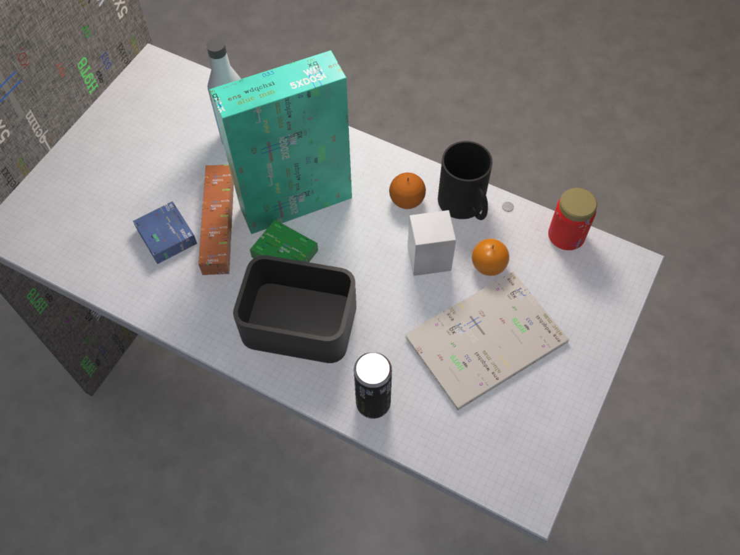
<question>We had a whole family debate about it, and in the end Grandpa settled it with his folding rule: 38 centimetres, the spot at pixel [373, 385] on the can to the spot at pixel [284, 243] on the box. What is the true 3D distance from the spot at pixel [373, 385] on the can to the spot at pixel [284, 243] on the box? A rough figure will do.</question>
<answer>38 centimetres</answer>
